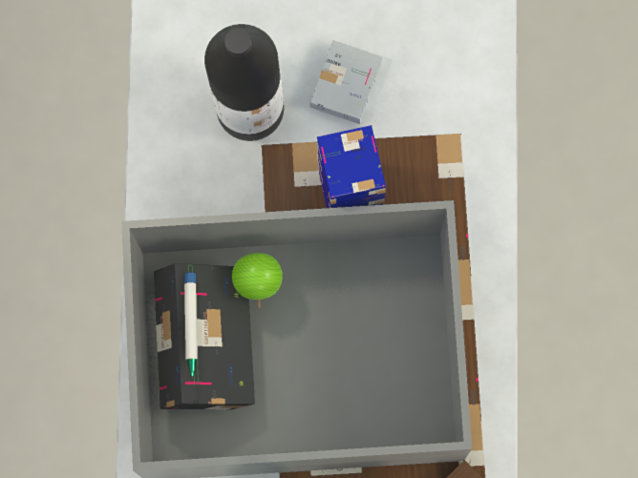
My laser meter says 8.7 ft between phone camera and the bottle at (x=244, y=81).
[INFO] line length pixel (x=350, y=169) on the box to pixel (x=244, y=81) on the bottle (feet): 0.6
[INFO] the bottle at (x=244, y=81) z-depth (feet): 8.7
